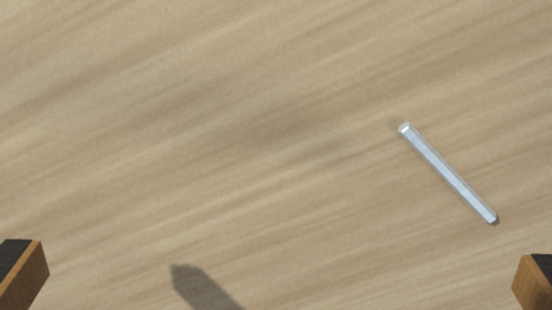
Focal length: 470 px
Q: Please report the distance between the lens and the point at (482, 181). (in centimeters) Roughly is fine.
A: 13 cm
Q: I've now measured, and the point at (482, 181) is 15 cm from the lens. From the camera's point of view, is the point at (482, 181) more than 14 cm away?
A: yes
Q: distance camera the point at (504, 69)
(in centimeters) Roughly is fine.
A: 13 cm
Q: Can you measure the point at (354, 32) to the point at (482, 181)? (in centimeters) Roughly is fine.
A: 6 cm
